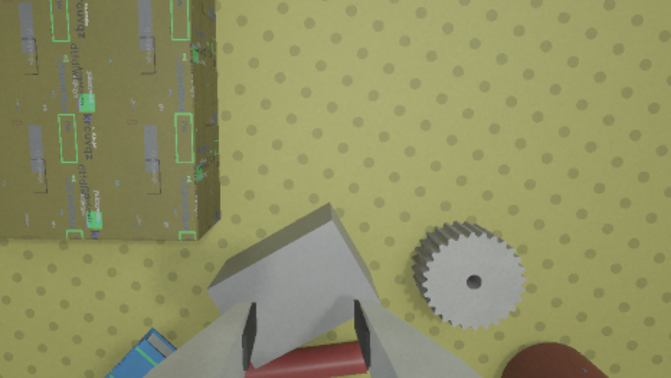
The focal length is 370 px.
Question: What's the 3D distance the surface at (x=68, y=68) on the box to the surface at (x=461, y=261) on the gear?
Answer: 20.9 centimeters

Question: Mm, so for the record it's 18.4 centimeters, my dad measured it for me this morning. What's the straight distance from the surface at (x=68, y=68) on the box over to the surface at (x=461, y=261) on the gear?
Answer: 18.4 centimeters

